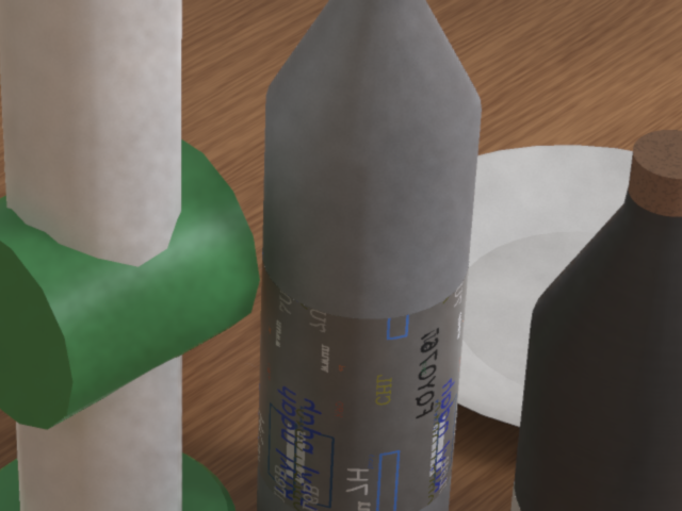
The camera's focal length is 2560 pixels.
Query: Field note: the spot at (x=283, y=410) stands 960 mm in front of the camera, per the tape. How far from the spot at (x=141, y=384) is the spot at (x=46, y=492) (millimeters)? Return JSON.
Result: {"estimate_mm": 63}
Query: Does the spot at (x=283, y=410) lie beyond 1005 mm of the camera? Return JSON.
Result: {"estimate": false}
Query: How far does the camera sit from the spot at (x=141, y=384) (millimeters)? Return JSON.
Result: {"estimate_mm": 910}
